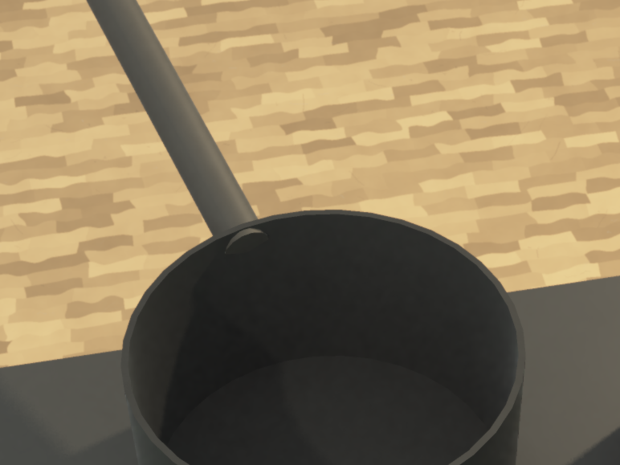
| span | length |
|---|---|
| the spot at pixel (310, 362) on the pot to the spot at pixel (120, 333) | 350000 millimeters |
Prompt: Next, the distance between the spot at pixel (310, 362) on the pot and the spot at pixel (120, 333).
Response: About 1164 millimeters, going by the photo. Is 350000 millimeters a typo?

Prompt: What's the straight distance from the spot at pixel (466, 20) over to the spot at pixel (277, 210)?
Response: They're about 393 millimeters apart.

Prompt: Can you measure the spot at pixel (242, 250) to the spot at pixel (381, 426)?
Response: Just about 106 millimeters.

